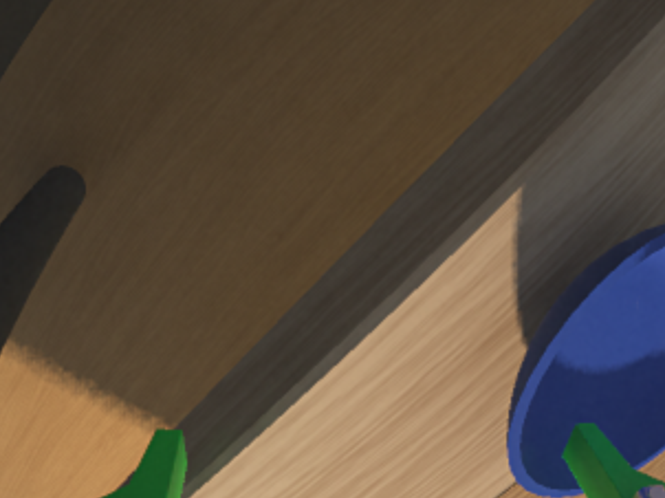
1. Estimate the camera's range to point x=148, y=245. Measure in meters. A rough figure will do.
~0.92 m
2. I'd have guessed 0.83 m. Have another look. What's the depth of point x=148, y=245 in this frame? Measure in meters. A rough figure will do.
~0.92 m
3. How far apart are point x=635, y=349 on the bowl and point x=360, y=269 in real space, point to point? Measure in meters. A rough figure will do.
~0.08 m
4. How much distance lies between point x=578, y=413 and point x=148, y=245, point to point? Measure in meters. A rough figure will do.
~0.9 m
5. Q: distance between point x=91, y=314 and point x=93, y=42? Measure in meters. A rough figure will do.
~0.53 m
